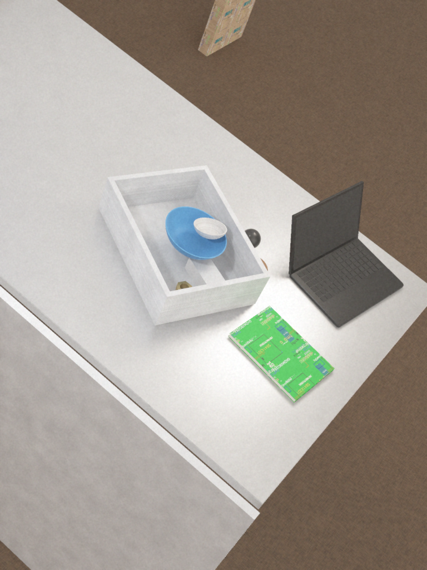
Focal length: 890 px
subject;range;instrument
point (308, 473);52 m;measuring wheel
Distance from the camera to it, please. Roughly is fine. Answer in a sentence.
Roughly 3.1 m. The 52 m figure must have the wrong number or unit.
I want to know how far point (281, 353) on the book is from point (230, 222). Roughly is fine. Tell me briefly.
0.4 m or so.
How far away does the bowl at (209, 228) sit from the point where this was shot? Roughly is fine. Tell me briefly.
The bowl at (209, 228) sits about 2.4 m away.
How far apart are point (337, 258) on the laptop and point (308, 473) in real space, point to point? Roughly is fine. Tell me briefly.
That's roughly 0.9 m.
